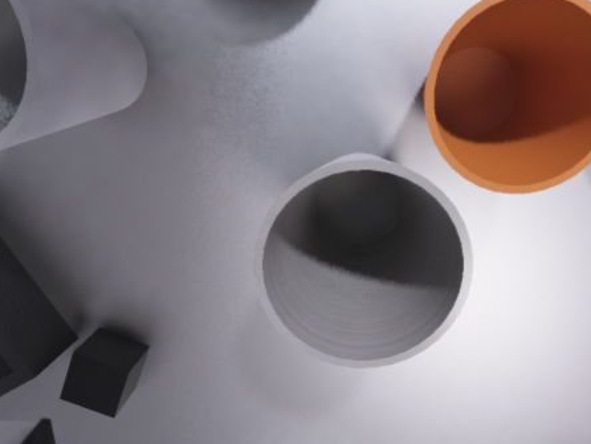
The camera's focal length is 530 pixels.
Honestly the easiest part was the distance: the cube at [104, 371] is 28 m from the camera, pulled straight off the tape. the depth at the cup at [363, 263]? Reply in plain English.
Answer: 25 cm from the camera.
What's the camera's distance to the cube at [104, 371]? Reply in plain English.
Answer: It looks closer to 28 cm, so I'd double-check that 28 m.
